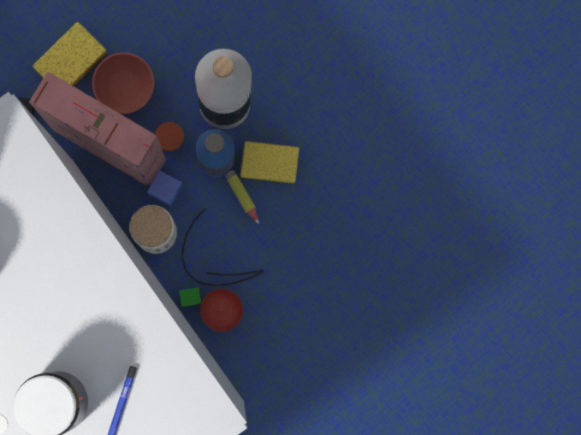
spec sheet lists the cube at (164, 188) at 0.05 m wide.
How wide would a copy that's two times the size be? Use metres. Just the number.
0.1
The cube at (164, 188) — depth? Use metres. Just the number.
2.46
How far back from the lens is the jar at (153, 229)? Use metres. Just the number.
2.35
